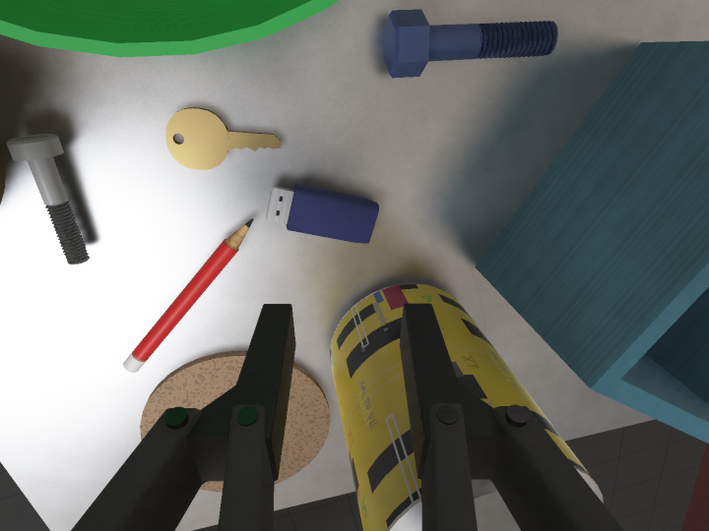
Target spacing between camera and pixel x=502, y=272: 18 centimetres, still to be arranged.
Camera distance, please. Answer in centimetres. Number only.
19.5
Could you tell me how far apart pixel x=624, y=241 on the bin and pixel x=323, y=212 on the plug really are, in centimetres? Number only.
11
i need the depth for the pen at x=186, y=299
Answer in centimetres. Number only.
18.7
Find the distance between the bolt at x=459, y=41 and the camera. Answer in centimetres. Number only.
15.4
